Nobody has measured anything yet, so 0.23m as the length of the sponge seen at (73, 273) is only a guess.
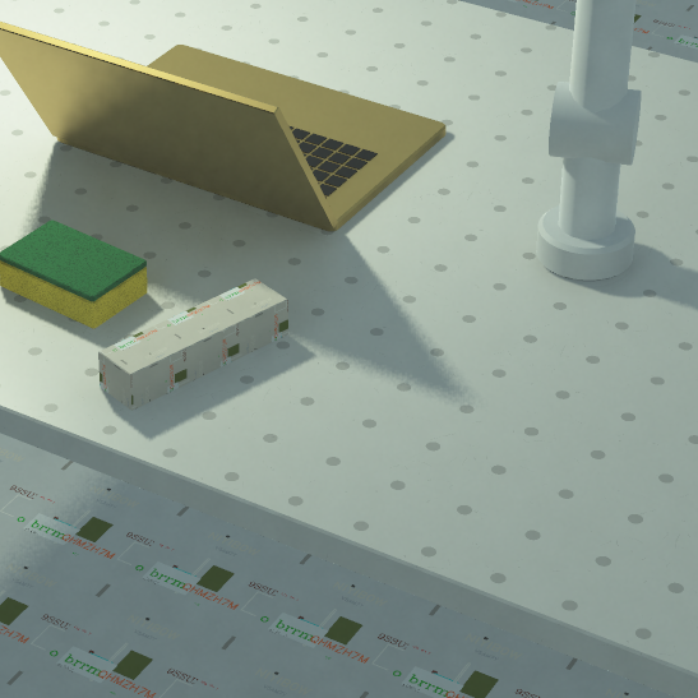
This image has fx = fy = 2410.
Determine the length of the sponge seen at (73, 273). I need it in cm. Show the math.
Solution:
Distance ≈ 213.2 cm
Edges: (9, 246), (135, 301)
Size in pixels = √((135 − 9)² + (301 − 246)²) = 137 px
True size = distance × size in pixels / focal length = 213.2 × 137 / 2410 = 12.1 cm
